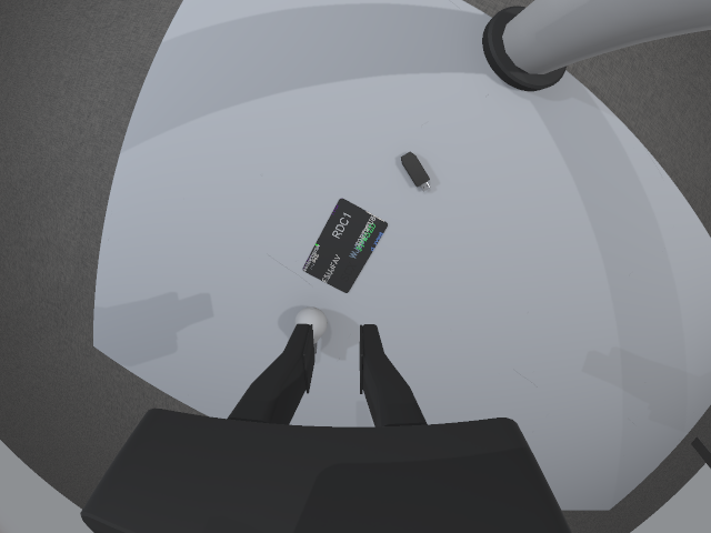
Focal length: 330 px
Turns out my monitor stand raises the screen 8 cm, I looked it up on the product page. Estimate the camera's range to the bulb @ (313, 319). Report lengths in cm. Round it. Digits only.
33
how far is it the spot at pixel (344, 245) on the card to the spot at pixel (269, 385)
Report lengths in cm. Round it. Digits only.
22
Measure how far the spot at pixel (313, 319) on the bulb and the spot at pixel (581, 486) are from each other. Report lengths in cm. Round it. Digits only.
69
